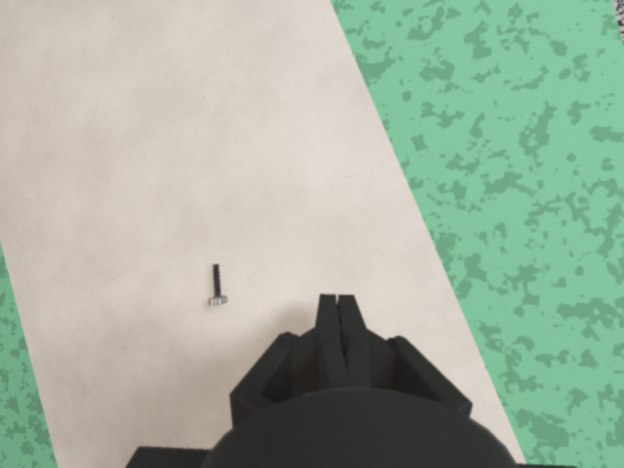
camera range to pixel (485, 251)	14.7 cm.
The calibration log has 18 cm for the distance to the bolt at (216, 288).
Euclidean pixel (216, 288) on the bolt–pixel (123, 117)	15.8 cm.
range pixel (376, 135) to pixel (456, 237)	8 cm.
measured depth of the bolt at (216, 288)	18 cm.
